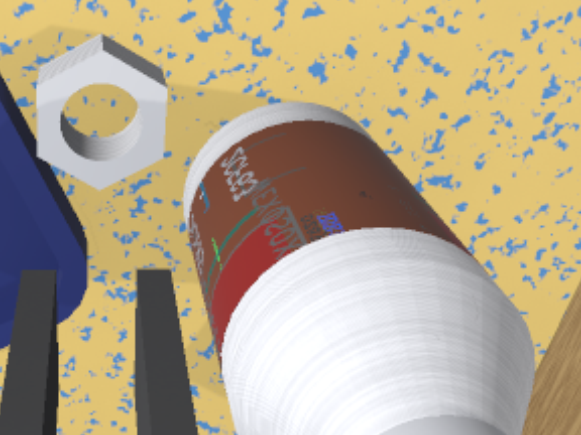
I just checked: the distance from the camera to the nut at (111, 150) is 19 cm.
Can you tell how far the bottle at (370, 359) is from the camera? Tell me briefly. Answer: 13 cm from the camera.
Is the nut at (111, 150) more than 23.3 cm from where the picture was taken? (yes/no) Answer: No
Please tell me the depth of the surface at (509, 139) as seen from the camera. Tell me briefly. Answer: Depth: 22.1 cm.
